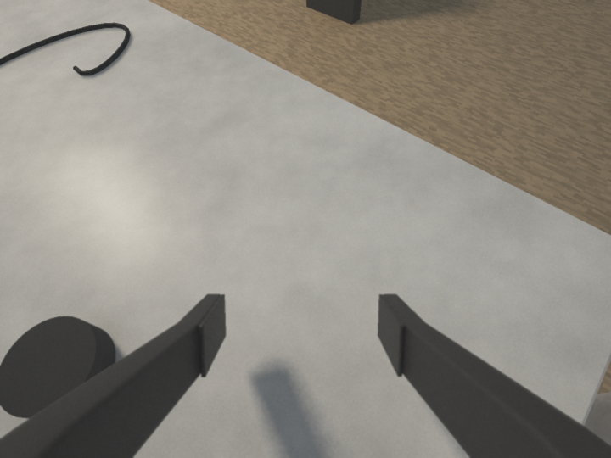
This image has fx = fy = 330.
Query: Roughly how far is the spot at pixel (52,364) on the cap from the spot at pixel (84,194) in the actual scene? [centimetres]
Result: It's about 11.4 centimeters.
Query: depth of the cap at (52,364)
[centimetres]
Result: The depth is 14.4 centimeters.
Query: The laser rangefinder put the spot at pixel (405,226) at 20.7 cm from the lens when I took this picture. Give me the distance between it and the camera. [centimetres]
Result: According to the information above, 20.7 centimeters.
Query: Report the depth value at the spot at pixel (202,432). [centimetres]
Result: 15.4 centimeters from the camera.
